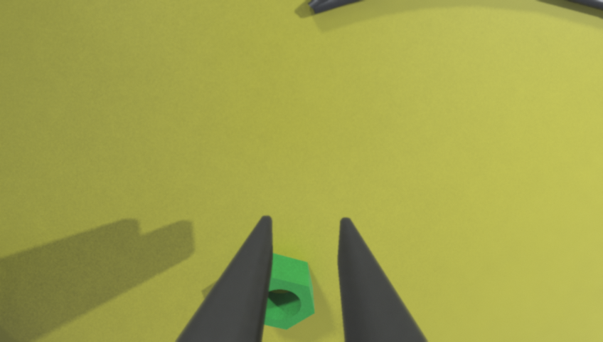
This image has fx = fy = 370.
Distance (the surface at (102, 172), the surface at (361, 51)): 96 mm
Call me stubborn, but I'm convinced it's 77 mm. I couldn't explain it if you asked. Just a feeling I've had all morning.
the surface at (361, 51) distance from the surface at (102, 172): 96 mm
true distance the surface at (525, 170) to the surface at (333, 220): 72 mm
